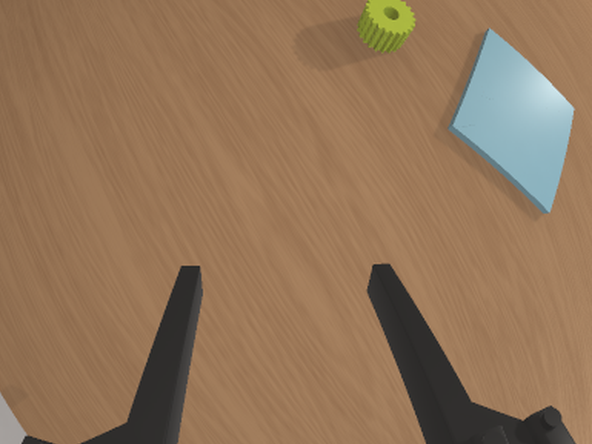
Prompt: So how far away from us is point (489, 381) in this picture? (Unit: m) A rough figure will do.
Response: 0.19

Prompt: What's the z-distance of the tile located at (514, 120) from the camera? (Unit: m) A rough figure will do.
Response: 0.19

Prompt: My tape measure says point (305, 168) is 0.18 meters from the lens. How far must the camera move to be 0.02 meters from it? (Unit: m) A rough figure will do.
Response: 0.16

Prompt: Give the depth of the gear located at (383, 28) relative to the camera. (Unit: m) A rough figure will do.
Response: 0.17

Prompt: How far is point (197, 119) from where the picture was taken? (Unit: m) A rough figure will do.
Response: 0.17

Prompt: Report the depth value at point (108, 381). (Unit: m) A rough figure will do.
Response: 0.16

